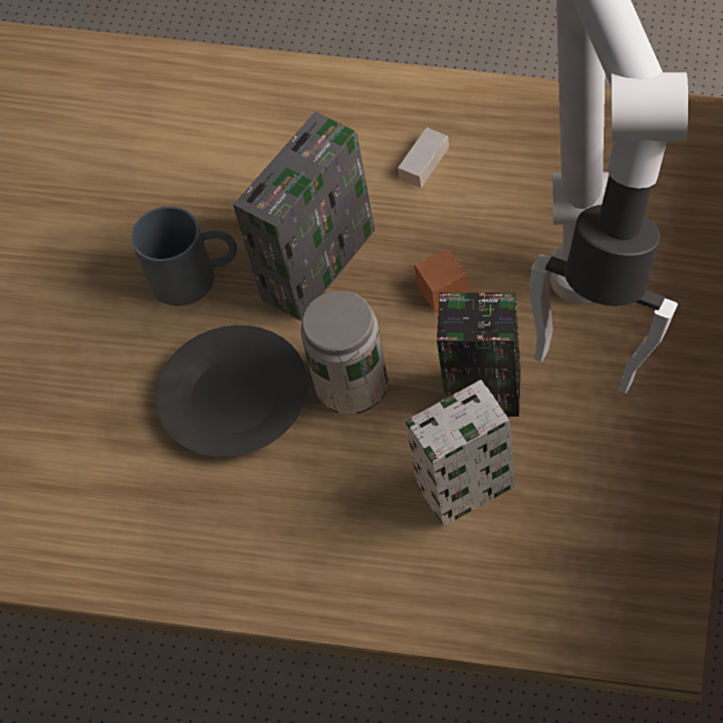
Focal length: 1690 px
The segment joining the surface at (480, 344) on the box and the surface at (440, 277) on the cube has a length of 0.21 metres.
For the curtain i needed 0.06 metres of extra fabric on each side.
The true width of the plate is 0.18 metres.
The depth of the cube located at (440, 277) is 2.01 metres.
